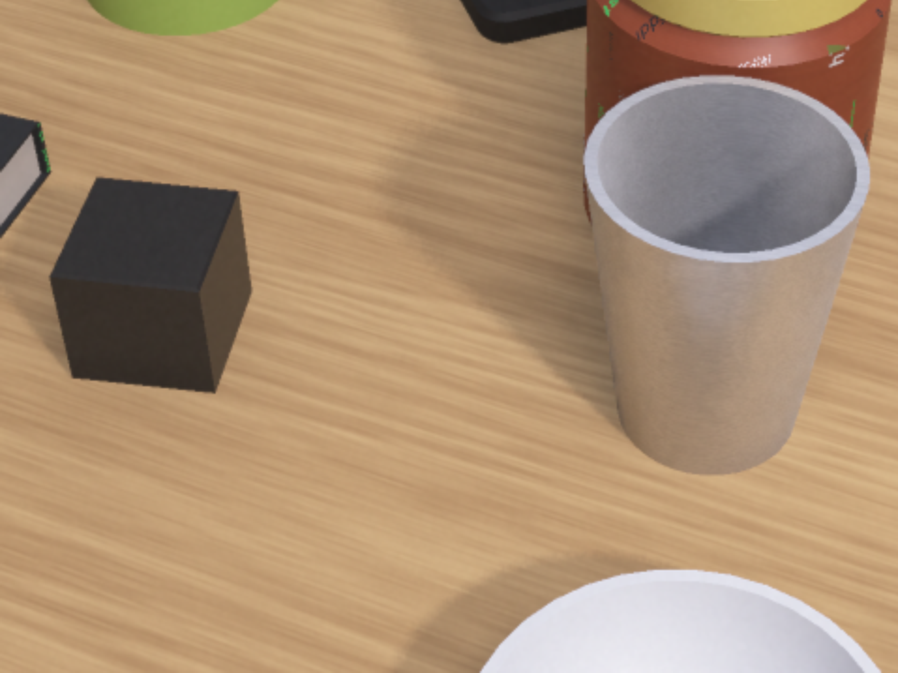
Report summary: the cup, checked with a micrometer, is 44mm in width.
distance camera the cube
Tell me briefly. The distance between the lens and the cube is 374mm.
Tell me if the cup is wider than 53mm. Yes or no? No
